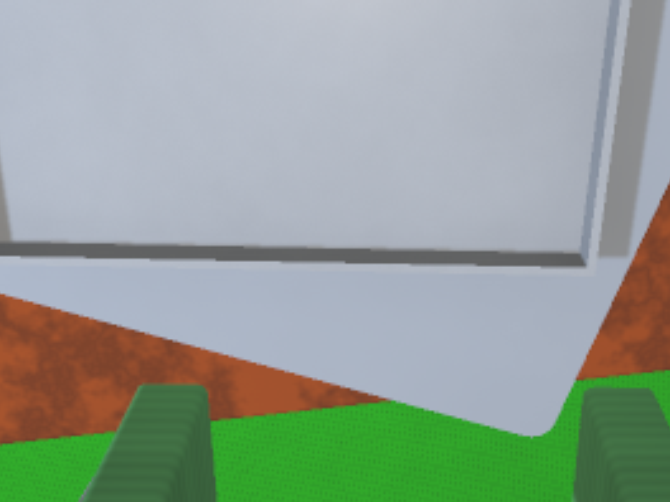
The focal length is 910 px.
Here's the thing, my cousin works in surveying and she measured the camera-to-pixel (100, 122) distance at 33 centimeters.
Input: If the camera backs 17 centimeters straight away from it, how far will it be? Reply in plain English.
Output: That comes to 50 centimeters.
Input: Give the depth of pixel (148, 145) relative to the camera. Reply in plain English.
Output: Relative to the camera, pixel (148, 145) sits at a depth of 33.3 centimeters.
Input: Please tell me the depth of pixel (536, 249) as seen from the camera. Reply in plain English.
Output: The distance from the camera to pixel (536, 249) is 34.2 centimeters.
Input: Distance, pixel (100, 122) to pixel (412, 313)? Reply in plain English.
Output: The straight-line distance between pixel (100, 122) and pixel (412, 313) is 13.7 centimeters.
